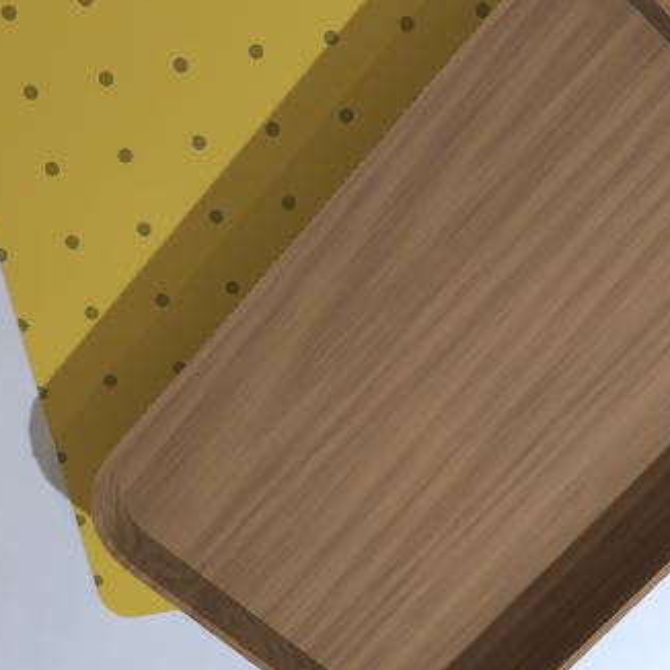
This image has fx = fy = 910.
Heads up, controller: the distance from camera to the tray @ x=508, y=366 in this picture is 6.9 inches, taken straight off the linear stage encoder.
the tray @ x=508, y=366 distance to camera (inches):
6.9
